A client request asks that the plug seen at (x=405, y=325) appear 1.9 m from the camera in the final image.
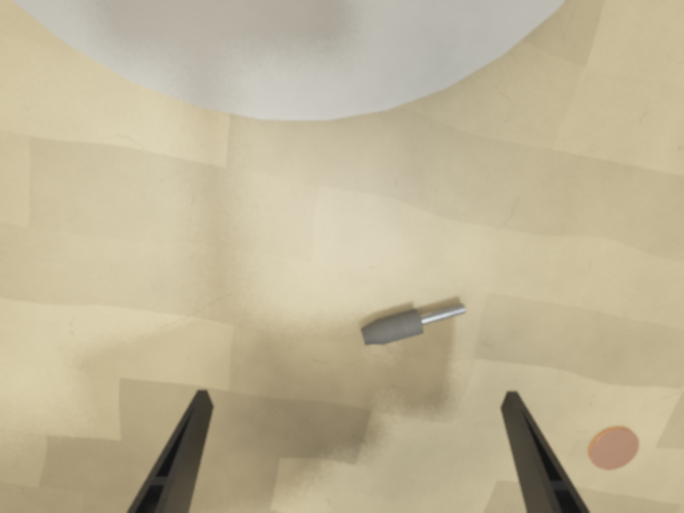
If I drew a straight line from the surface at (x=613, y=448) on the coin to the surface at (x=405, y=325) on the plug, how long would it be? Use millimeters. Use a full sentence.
The Euclidean distance from the surface at (x=613, y=448) on the coin to the surface at (x=405, y=325) on the plug measures 120 millimetres.
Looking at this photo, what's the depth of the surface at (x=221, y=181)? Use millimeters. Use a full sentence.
The z-distance from the camera to the surface at (x=221, y=181) is 142 millimetres.
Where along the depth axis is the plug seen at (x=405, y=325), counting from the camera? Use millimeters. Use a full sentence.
The plug seen at (x=405, y=325) sits 152 millimetres from the camera.
